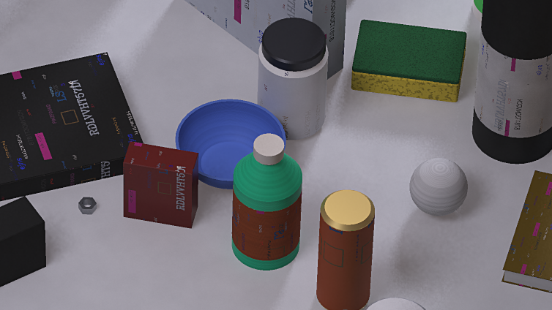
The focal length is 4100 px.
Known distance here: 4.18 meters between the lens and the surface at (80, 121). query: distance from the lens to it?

4.18 meters

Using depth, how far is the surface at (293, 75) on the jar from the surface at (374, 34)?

0.16 meters

